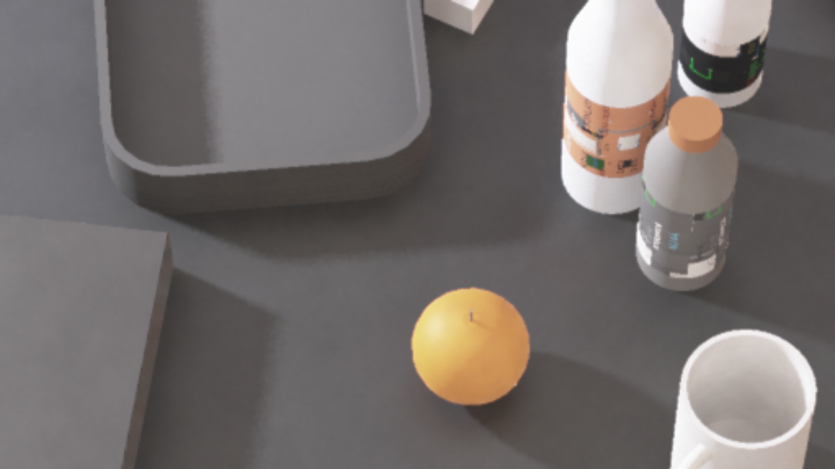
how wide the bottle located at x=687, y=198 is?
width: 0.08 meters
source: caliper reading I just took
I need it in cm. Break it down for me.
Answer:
True size ≈ 8.0 cm (your figure)
No estimate is needed, so the answer is 8.0 cm.
